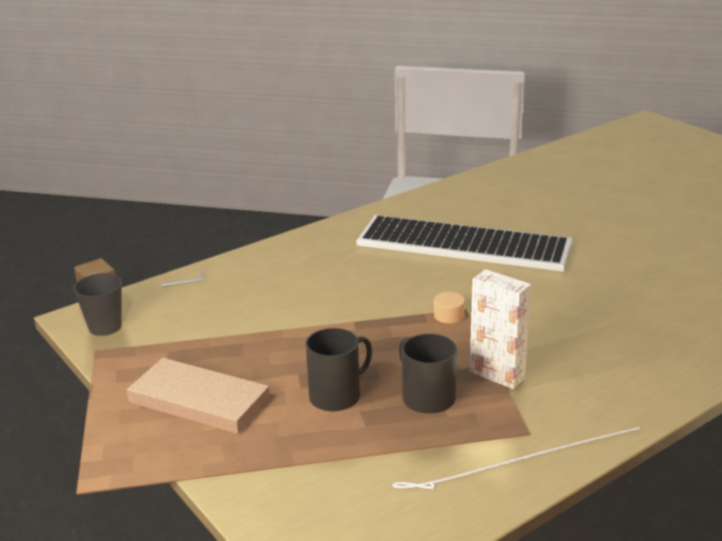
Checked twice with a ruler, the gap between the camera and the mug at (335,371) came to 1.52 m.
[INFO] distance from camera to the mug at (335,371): 1.52 m
